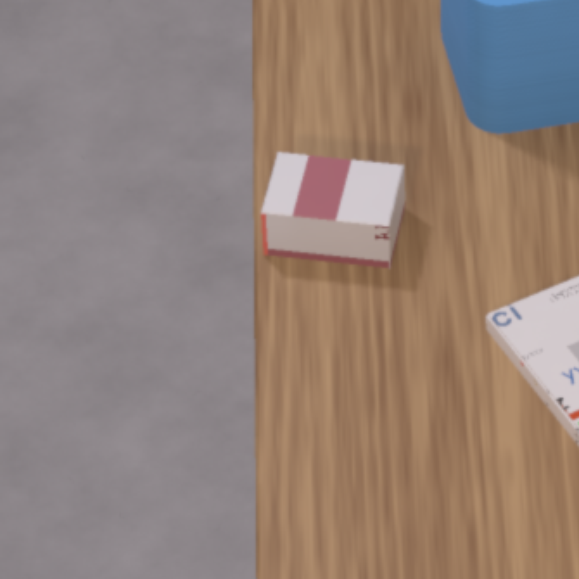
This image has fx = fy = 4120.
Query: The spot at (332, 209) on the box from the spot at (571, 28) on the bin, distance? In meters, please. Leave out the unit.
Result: 0.15
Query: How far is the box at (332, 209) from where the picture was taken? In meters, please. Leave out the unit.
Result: 1.99
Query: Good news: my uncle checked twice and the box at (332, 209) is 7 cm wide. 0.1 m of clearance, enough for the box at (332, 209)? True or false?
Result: True.
